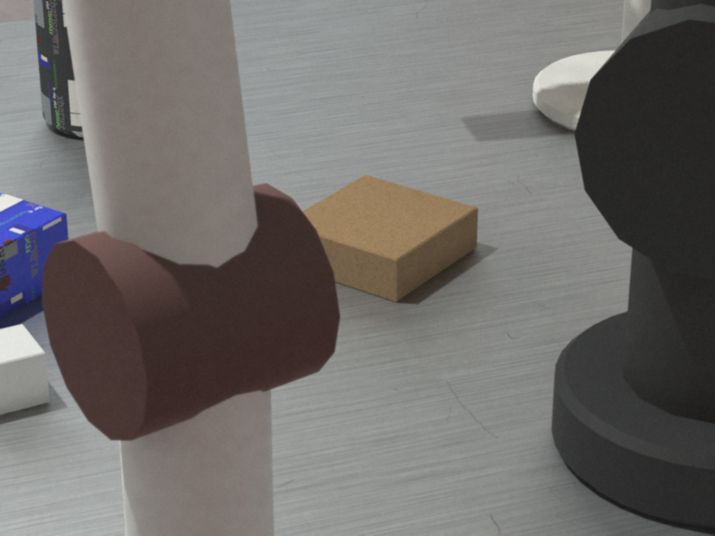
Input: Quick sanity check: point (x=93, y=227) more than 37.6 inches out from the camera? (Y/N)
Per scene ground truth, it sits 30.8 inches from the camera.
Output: N.
